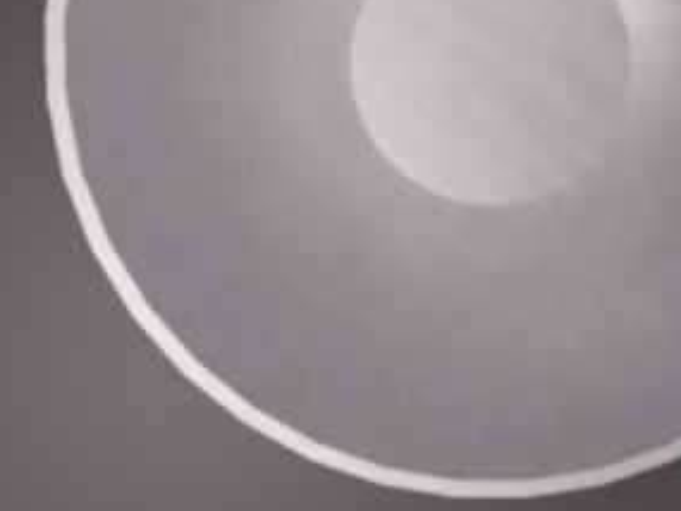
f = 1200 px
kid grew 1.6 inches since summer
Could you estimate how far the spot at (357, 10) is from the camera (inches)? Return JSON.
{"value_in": 11}

